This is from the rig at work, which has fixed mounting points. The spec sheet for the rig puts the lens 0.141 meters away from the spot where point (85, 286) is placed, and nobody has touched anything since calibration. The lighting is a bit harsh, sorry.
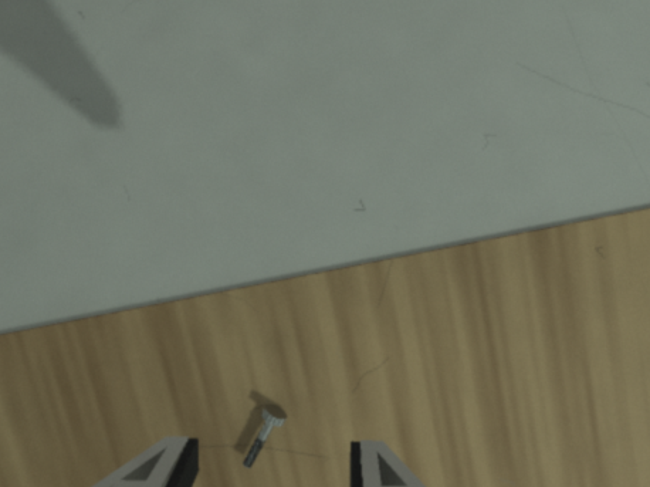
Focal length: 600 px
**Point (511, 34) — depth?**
The range from the camera to point (511, 34) is 0.128 meters.

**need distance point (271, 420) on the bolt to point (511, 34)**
The 3D distance between point (271, 420) on the bolt and point (511, 34) comes to 0.102 meters.

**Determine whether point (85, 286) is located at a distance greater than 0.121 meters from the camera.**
Yes

